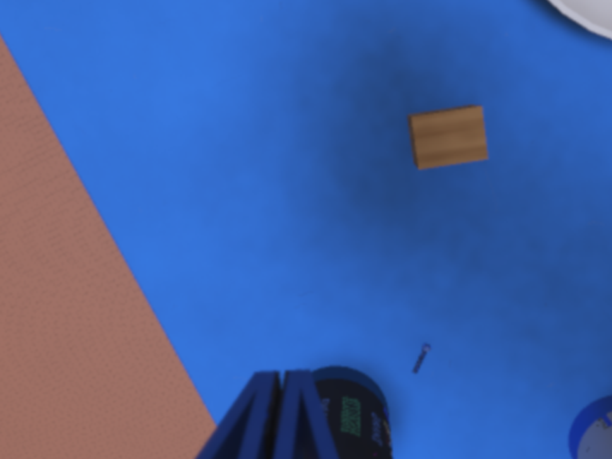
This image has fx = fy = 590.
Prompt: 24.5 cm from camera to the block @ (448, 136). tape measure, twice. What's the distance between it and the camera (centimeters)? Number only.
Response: 24.5

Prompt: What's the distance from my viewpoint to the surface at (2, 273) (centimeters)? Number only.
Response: 91.7

